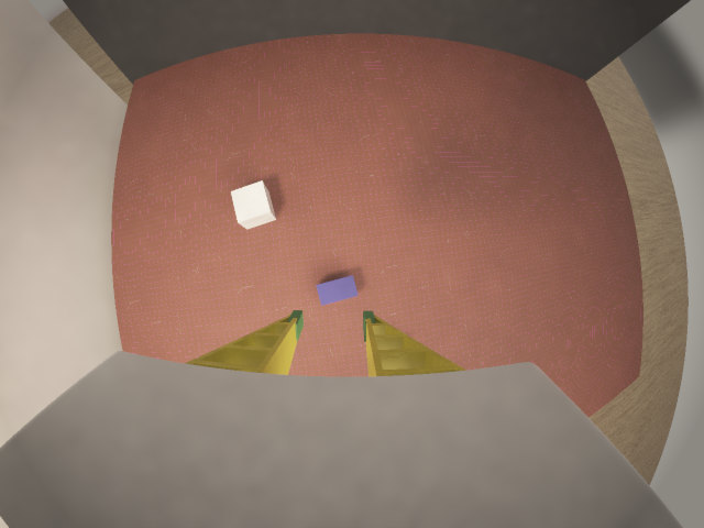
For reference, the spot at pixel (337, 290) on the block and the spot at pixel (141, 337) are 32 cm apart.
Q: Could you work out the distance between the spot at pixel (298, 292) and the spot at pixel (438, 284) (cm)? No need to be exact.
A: A straight line from the spot at pixel (298, 292) to the spot at pixel (438, 284) would be 20 cm long.
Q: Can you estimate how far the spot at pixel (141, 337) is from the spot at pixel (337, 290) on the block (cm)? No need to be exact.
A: From the spot at pixel (337, 290) on the block to the spot at pixel (141, 337) it is 32 cm.
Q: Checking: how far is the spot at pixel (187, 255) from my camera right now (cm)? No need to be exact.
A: The distance between the lens and the spot at pixel (187, 255) is 35 cm.
